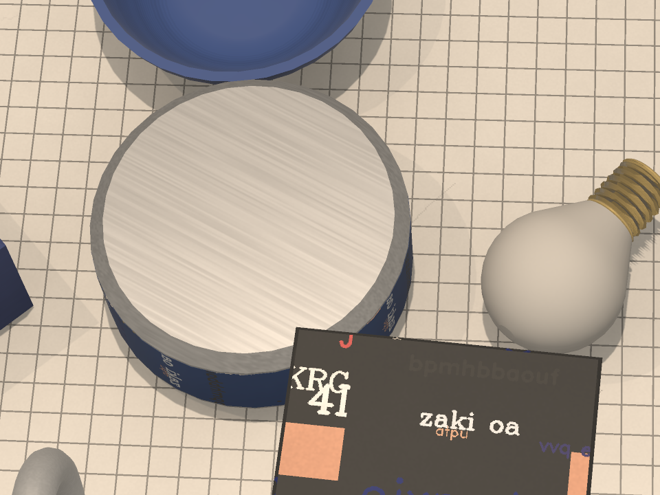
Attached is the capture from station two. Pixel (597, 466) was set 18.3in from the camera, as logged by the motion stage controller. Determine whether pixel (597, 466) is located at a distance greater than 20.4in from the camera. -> No.
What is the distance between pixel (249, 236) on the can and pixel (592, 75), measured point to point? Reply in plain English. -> I get 3.5in.
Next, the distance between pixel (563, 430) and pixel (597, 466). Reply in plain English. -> 5.2in
